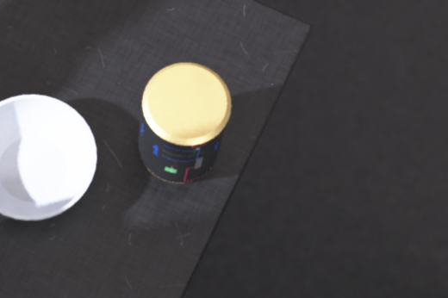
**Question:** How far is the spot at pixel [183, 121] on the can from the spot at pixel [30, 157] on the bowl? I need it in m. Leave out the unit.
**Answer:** 0.169

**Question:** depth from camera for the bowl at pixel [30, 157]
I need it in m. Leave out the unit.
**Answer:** 1.07

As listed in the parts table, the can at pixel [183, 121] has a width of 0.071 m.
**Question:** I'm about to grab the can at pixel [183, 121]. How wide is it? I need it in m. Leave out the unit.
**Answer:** 0.071

